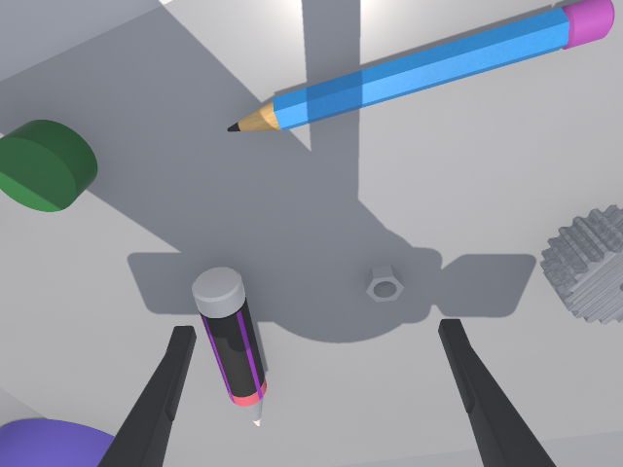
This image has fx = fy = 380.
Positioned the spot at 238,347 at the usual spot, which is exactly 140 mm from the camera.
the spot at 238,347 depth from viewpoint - 140 mm
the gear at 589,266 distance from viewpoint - 110 mm
